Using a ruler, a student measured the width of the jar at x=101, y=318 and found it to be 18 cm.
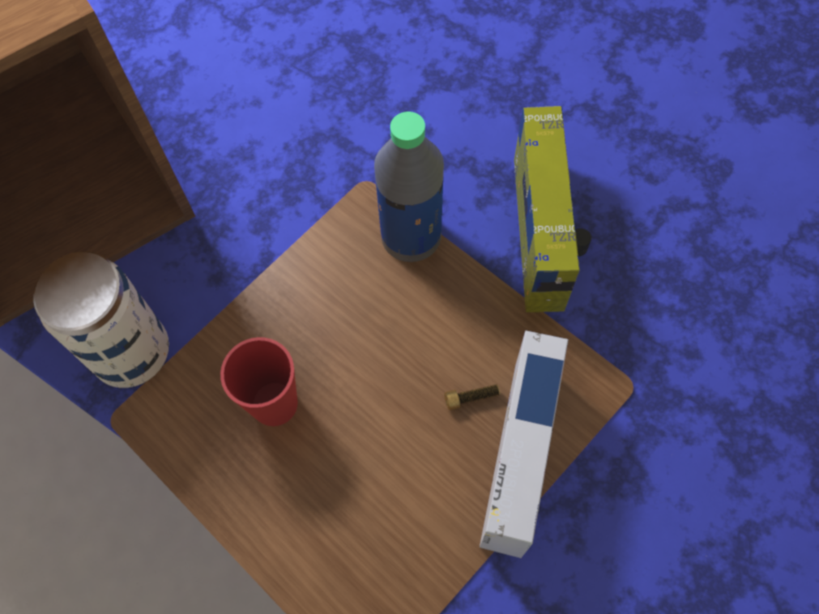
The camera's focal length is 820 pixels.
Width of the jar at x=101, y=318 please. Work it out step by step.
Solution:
Physical size = 18.0 cm (your figure)
So the width is 18.0 cm.
